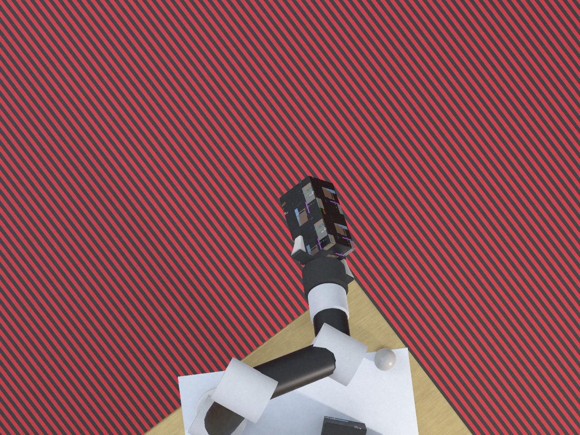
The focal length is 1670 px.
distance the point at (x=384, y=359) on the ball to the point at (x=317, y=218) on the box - 1 foot.
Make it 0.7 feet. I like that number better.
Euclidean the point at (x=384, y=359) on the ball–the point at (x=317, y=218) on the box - 1 foot.
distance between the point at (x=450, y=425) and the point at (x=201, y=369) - 2.9 feet.
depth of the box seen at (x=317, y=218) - 9 feet.
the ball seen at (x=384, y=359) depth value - 9.5 feet.
